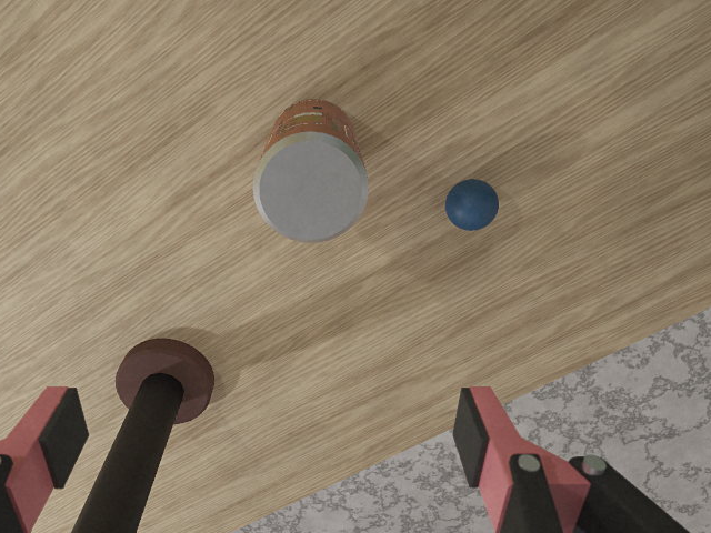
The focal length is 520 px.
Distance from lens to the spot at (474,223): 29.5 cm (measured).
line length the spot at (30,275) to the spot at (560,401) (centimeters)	90.6
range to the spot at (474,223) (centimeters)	29.5
